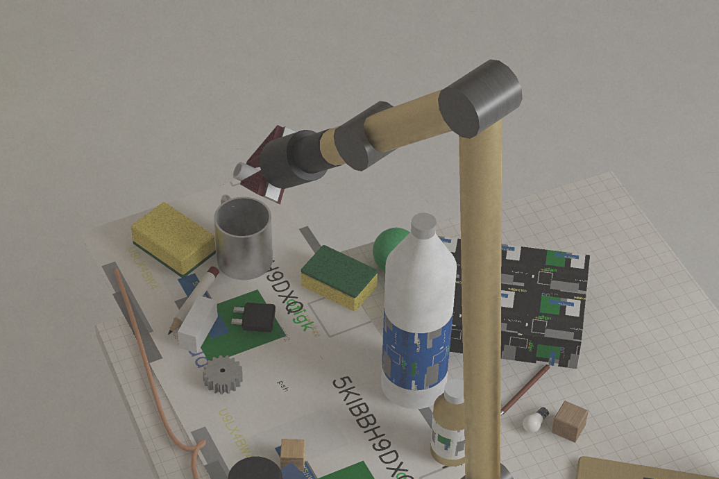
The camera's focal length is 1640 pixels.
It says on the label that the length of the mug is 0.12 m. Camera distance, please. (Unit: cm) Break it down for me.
Real size ≈ 12.0 cm (given)
Edge pixels: (241, 197), (244, 279)
Apparent size = √((244 − 241)² + (279 − 197)²) = 82 px
Distance = focal length × real size / apparent size = 1640 × 12.0 / 82 = 240.0 cm
